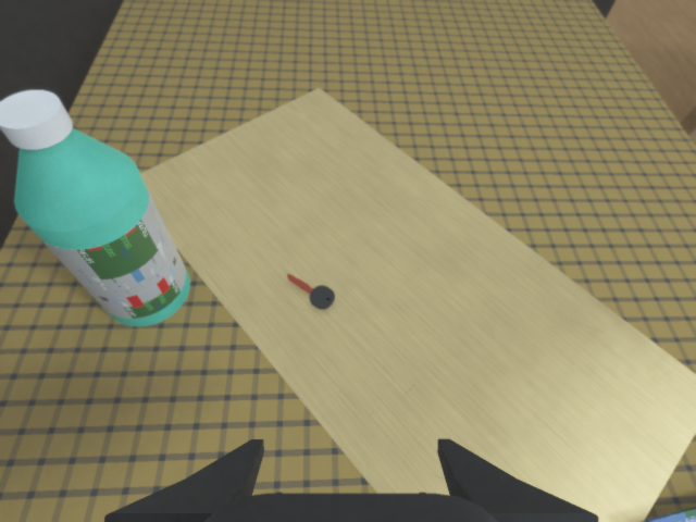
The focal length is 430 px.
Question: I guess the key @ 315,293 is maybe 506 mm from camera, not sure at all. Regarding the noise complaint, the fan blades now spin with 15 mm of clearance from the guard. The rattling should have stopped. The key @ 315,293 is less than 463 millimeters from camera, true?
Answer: Yes

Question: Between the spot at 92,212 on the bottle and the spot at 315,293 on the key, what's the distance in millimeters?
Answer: In the real scene, the spot at 92,212 on the bottle and the spot at 315,293 on the key are separated by 179 millimeters, point to point.

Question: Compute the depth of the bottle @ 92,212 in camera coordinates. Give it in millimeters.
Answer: The depth of the bottle @ 92,212 is 239 millimeters.

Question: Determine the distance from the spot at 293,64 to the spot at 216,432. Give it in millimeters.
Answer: Straight-line distance, the spot at 293,64 to the spot at 216,432: 453 millimeters.

